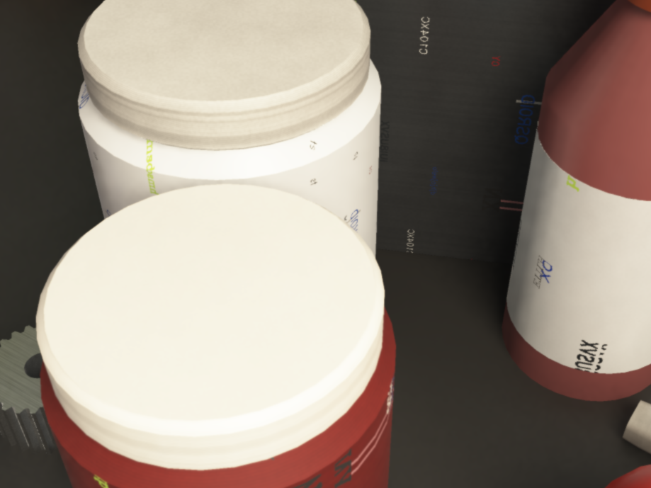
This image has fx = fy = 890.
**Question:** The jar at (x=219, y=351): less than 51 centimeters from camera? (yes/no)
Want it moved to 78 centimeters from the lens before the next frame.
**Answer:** Yes

